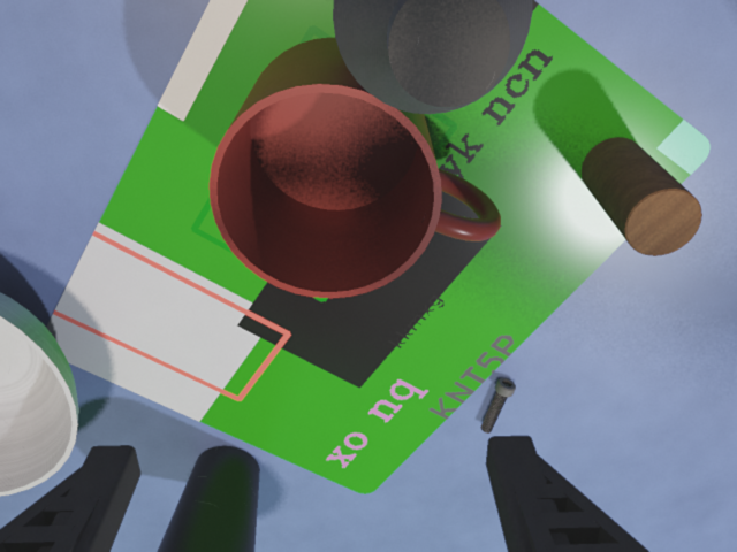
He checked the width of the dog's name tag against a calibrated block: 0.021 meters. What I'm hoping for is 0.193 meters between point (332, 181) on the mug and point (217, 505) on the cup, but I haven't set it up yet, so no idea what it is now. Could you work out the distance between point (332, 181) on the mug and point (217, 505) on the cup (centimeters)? Estimated: 21.4 cm.
